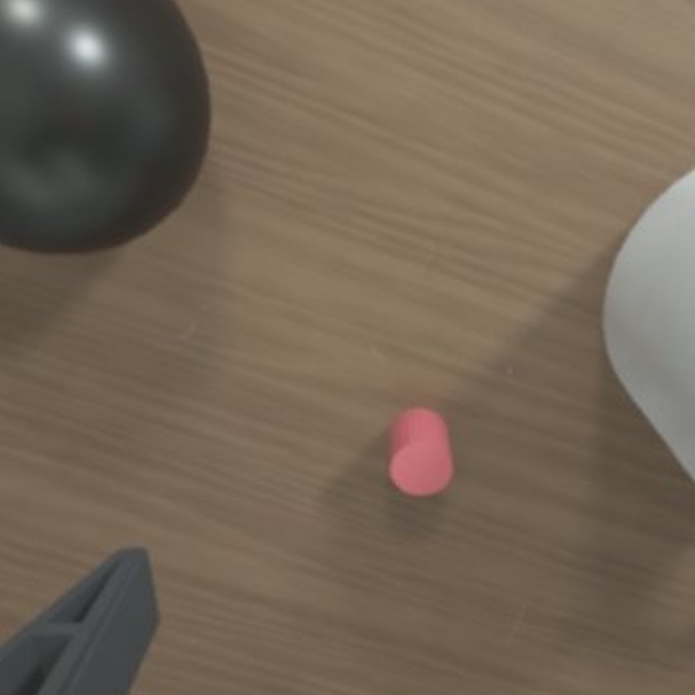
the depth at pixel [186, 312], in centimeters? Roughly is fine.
Approximately 21 centimeters.
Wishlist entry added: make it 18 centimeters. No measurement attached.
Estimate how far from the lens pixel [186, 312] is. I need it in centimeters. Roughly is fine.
Approximately 21 centimeters.
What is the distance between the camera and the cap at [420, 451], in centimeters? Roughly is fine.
Approximately 19 centimeters.
